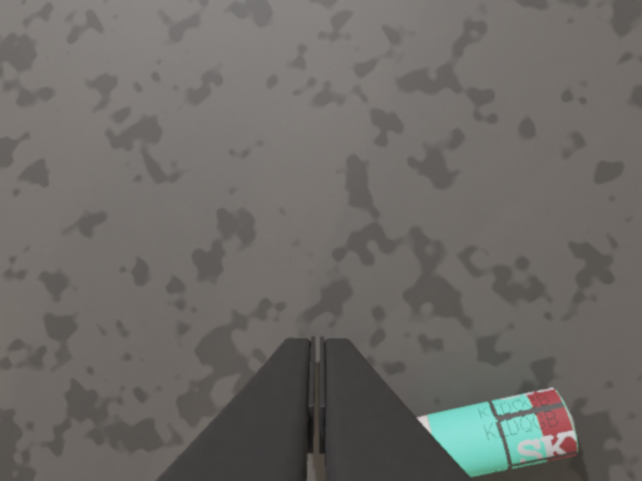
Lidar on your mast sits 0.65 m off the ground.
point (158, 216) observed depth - 0.139 m
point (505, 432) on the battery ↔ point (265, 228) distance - 0.072 m
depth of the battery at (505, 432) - 0.112 m
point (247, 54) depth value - 0.137 m
